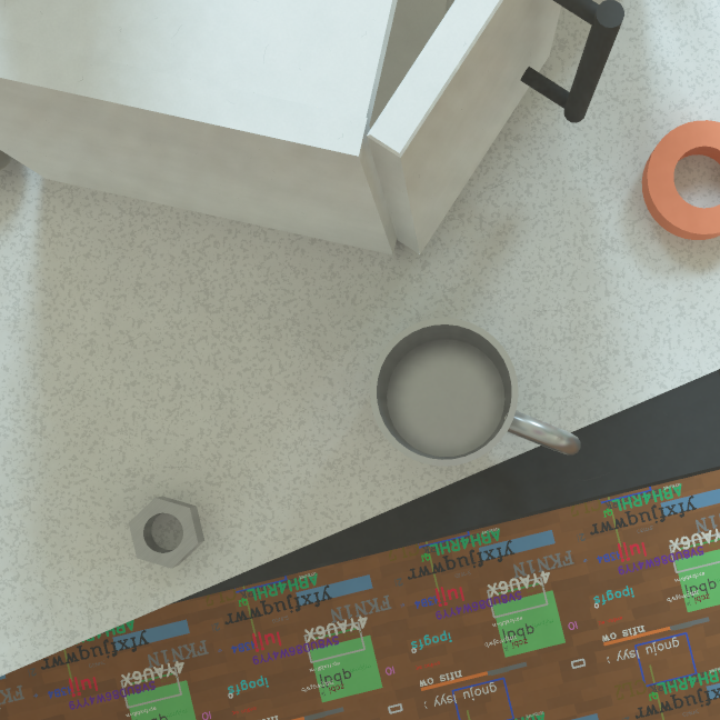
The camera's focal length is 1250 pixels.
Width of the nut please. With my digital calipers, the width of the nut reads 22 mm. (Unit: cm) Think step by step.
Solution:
Actual size ≈ 2.2 cm (from the question)
Answer: 2.2 cm
